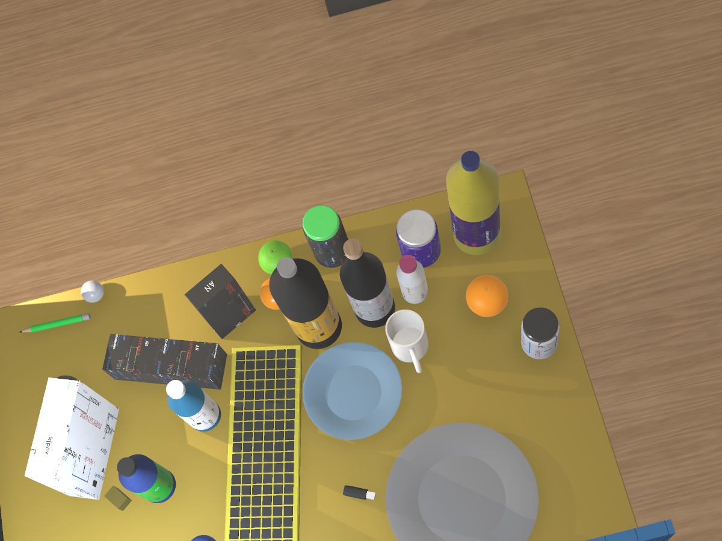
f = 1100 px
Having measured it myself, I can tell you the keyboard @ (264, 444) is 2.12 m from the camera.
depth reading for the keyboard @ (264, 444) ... 2.12 m
